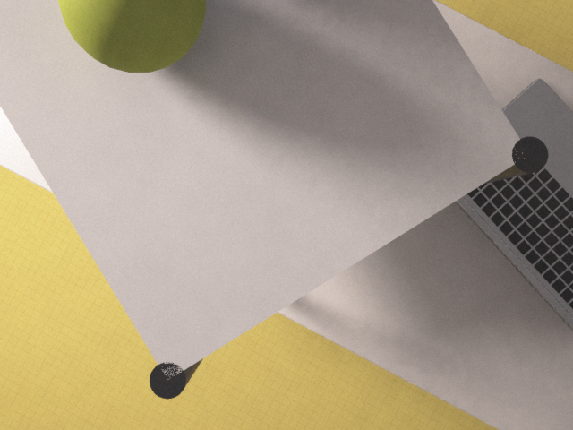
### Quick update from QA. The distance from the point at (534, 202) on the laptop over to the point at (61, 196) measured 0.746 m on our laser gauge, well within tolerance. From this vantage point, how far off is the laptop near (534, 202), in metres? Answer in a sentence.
It's 0.84 m away.

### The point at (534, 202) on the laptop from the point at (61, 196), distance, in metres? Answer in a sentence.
I get 0.746 m.

